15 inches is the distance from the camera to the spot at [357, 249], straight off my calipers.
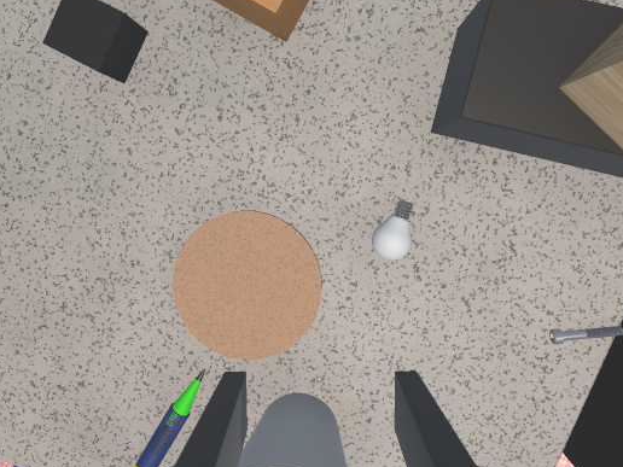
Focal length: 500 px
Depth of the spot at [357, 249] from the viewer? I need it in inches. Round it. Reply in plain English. It's 15 inches away.
